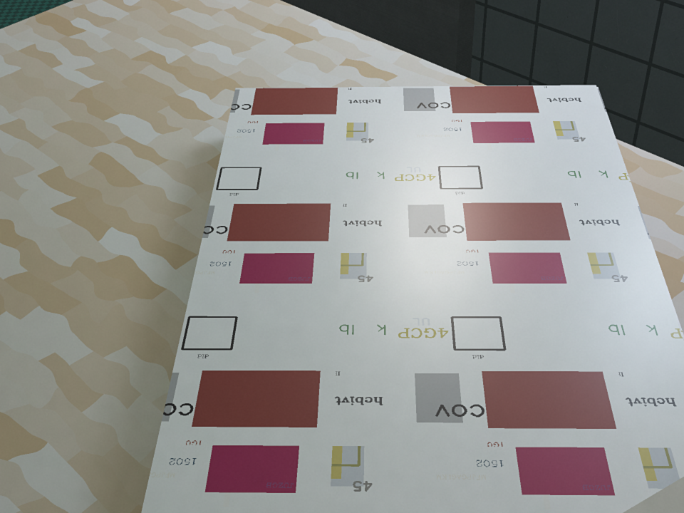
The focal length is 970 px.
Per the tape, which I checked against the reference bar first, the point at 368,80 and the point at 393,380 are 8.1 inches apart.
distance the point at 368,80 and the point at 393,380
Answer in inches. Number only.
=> 8.1
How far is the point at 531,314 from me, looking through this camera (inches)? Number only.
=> 11.5
